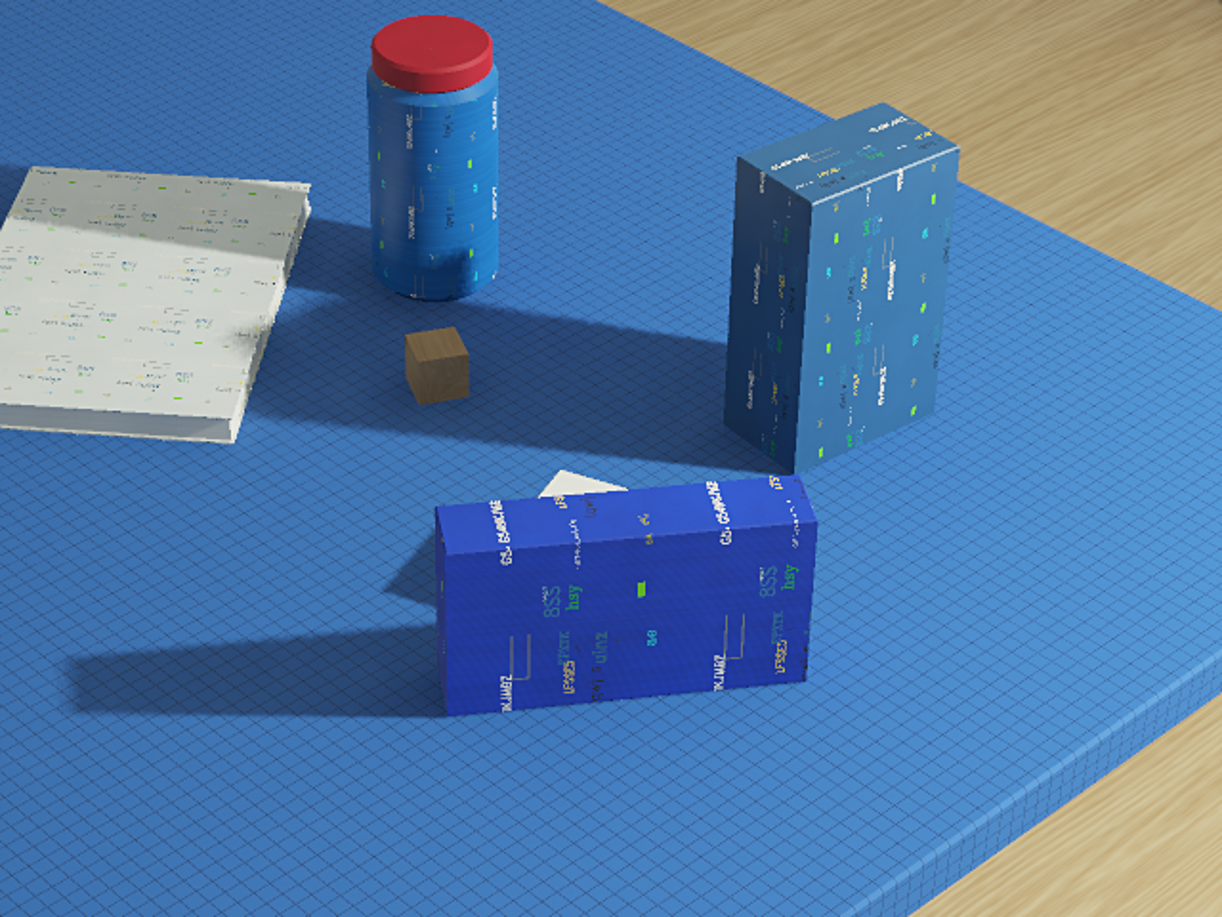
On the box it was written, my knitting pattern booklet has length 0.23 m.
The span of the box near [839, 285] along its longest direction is 0.17 m.
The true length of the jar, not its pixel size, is 0.15 m.
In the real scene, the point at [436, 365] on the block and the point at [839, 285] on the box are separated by 0.22 m, point to point.
